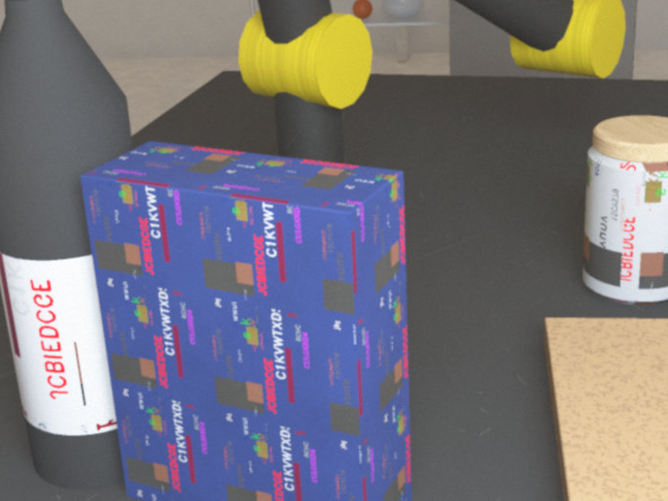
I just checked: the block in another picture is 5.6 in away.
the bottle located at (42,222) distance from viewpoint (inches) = 24
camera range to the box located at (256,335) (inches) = 22.7
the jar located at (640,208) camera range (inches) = 33
